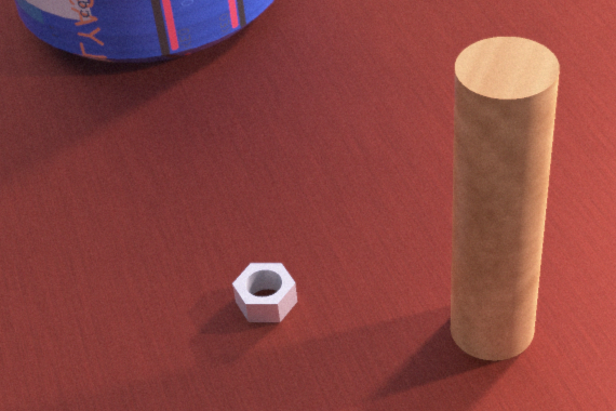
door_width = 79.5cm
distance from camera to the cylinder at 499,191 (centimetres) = 22.3
